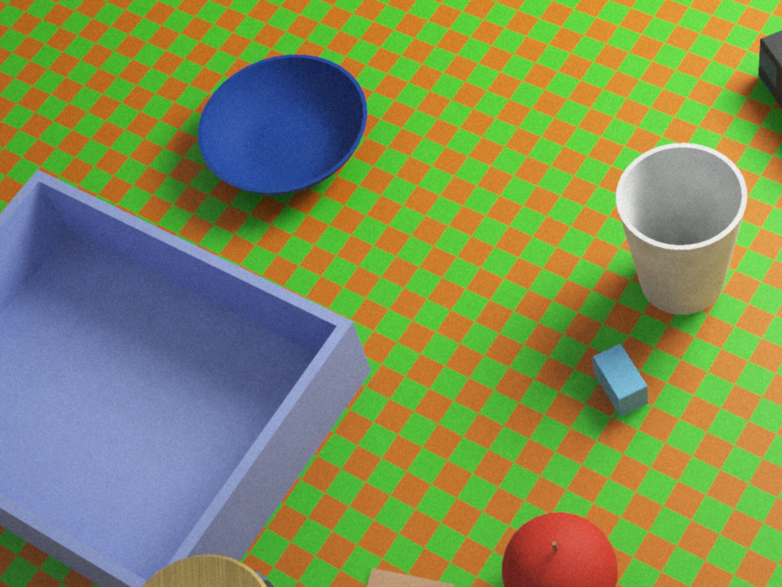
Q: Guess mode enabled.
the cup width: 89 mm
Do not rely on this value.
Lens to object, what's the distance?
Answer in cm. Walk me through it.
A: Real span ≈ 7.4 cm
Edges: (618, 210), (735, 243)
Span in the image = √((735 − 618)² + (243 − 210)²) = 122 px
Focal length ≈ 1540 px
Depth = focal length × real span / span in the image = 1540 × 7.4 / 122 = 93.4 cm
